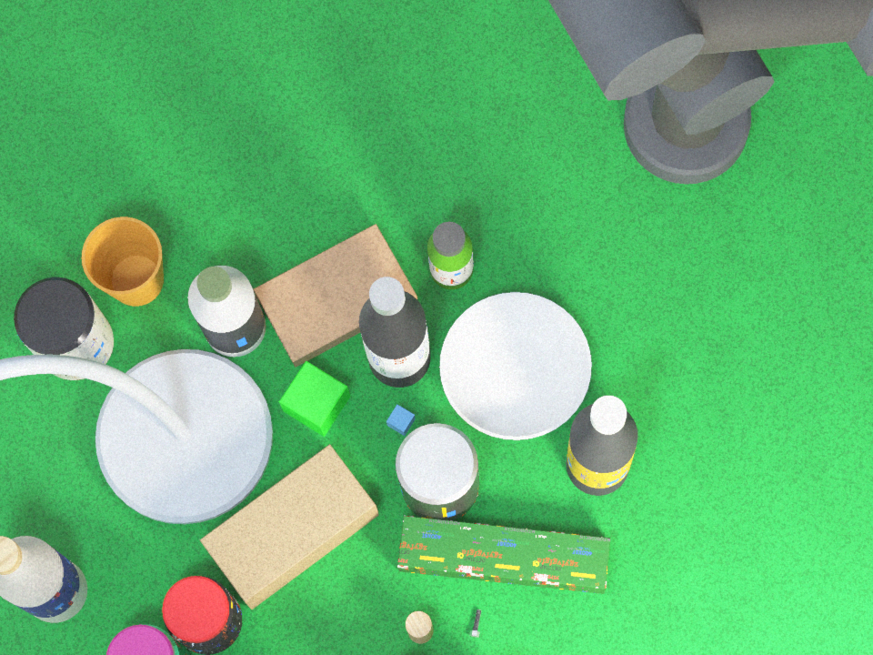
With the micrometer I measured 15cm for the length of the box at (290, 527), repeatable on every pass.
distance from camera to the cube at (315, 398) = 209cm
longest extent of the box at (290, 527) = 15cm
